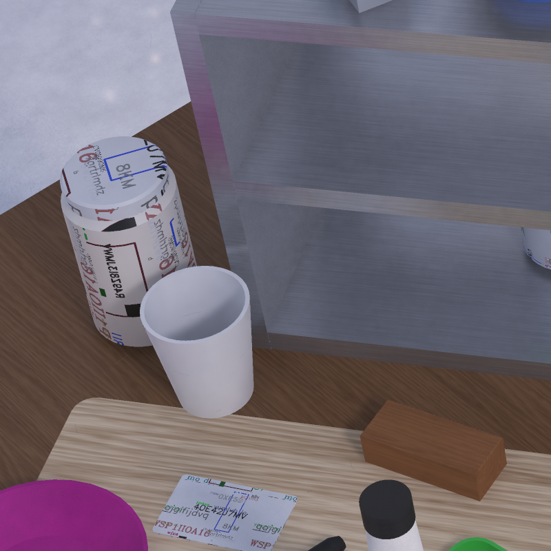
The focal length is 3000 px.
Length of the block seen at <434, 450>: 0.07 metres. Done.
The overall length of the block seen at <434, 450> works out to 0.07 metres.
